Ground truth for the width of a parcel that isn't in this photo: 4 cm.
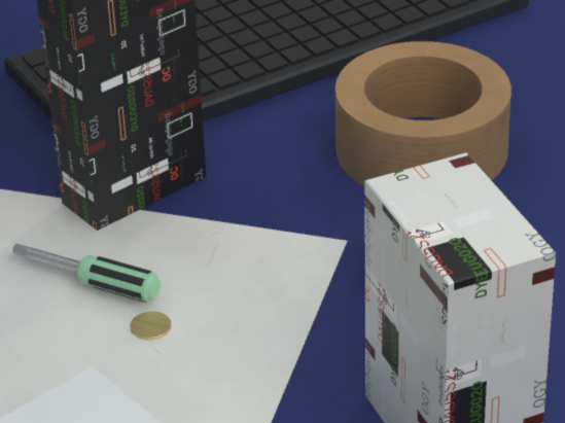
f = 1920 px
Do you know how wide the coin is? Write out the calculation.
Distance from the camera ≈ 111.6 cm
Edge pixels: (130, 325), (171, 325)
Size in pixels = 171 − 130 = 41 px
Real size = distance from the camera × size in pixels / focal length = 111.6 × 41 / 1920 = 2.4 cm
